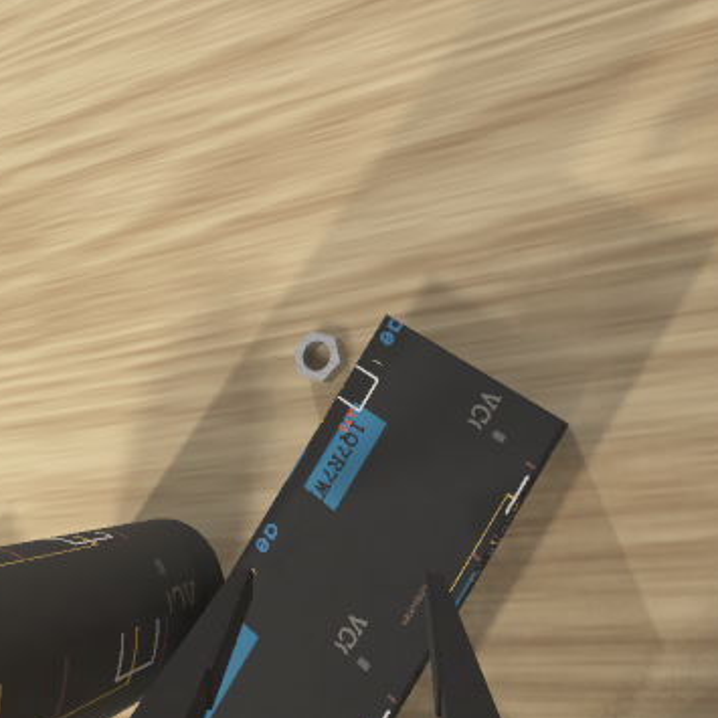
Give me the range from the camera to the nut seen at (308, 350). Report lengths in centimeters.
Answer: 22.8 centimeters
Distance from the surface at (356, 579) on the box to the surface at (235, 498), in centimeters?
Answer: 6.9 centimeters
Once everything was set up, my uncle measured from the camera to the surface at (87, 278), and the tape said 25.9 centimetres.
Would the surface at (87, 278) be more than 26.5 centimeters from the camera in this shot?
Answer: No
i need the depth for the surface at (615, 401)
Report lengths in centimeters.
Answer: 18.5 centimeters
